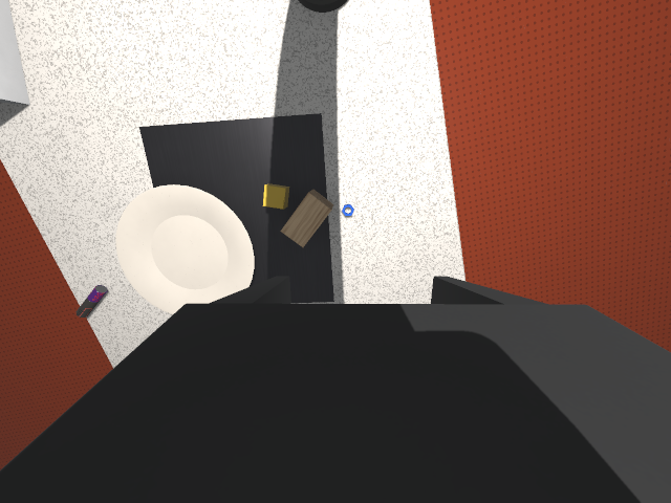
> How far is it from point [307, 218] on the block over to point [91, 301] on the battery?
402 millimeters
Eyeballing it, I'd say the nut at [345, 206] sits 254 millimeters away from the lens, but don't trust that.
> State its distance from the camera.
422 millimeters
